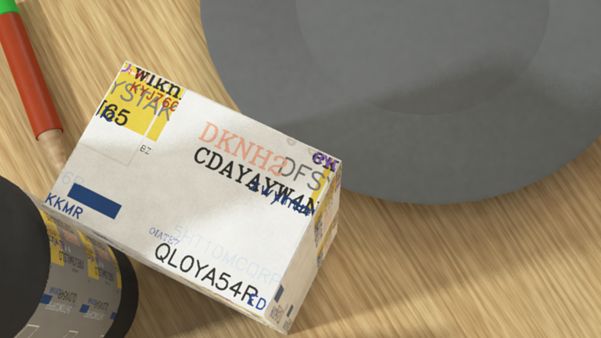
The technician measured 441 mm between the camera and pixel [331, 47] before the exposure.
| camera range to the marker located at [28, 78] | 430 mm. |
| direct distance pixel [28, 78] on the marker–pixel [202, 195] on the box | 201 mm. |
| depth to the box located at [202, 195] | 273 mm. |
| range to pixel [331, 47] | 441 mm. |
